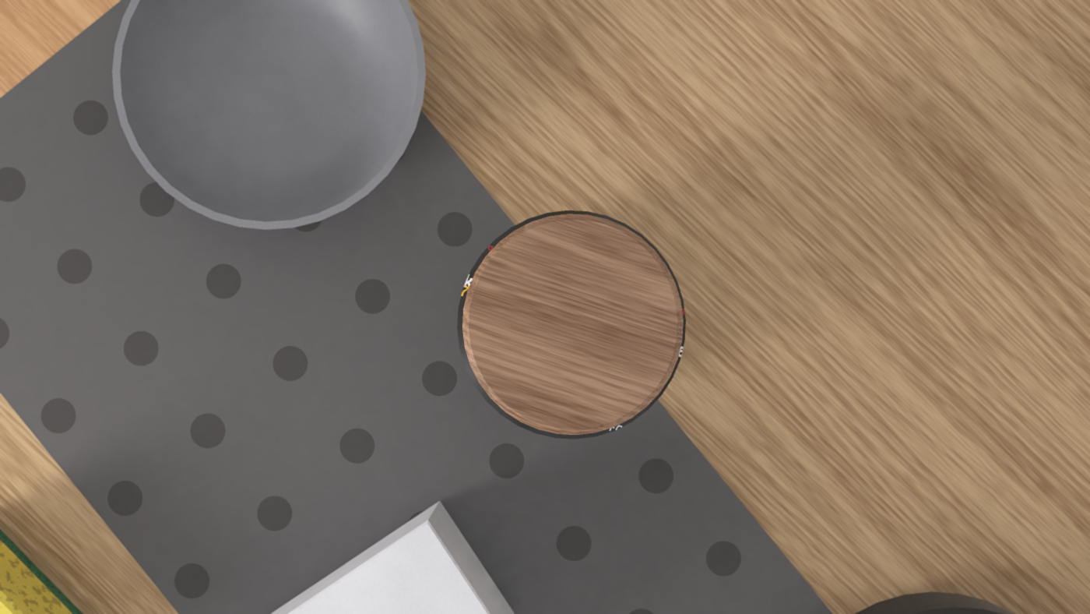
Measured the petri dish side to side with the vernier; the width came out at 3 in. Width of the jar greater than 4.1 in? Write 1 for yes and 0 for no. 0
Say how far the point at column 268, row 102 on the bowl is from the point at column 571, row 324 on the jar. 7.7 in
